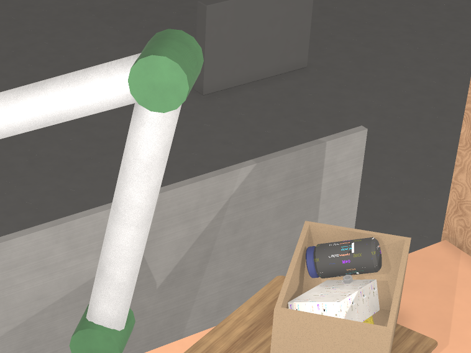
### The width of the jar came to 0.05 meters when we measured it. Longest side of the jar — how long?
It's 0.11 meters long.

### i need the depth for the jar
1.68 meters.

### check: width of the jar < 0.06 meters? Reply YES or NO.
YES.

